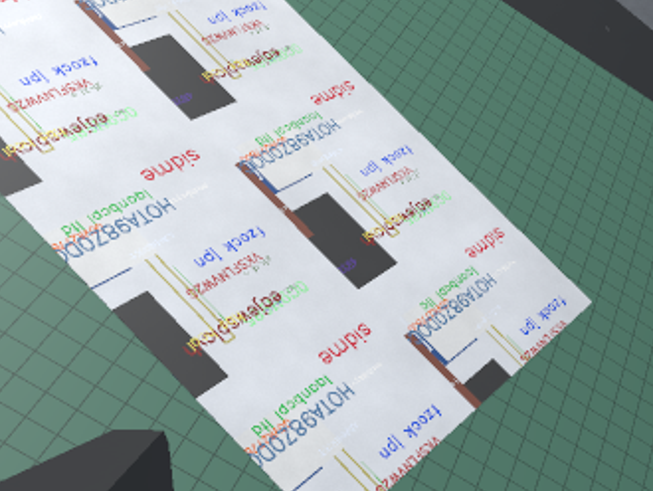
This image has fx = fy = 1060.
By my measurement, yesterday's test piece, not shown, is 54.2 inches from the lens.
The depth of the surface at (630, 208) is 23.4 inches.
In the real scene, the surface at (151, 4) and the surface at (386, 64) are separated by 5 inches, point to point.
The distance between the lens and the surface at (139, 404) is 15.8 inches.
